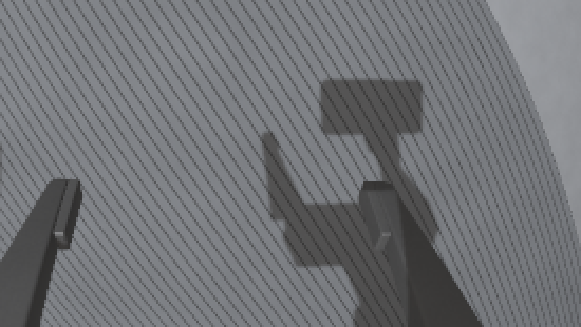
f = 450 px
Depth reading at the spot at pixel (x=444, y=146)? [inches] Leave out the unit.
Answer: 14
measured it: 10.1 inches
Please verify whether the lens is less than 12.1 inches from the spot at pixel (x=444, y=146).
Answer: Yes
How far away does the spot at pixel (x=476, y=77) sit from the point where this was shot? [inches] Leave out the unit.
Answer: 9.9
